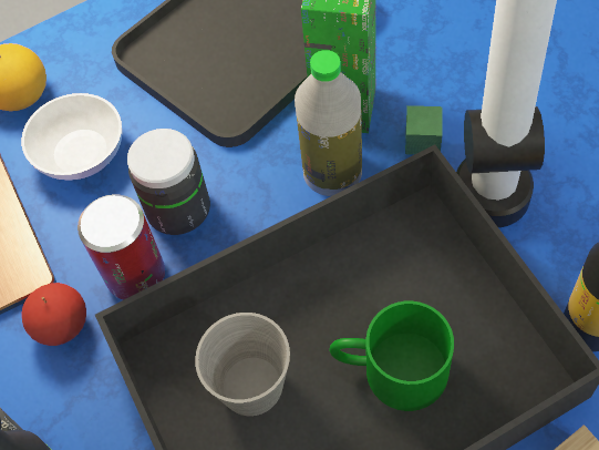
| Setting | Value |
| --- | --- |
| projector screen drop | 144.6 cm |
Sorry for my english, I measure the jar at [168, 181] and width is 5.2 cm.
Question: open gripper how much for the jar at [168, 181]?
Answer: 5.2 cm.

